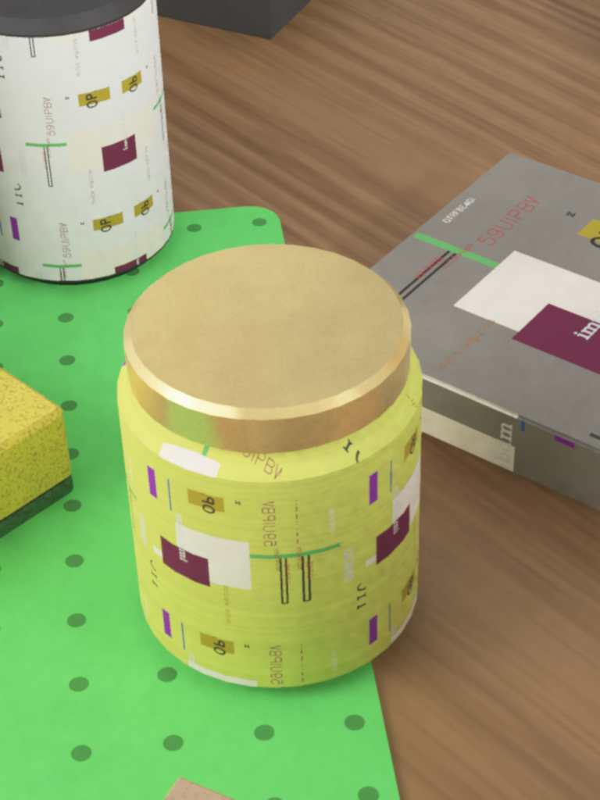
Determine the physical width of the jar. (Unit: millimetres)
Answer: 81 millimetres
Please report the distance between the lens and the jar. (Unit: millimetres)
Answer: 456 millimetres
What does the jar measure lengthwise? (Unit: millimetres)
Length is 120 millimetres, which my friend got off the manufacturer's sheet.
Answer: 120 millimetres
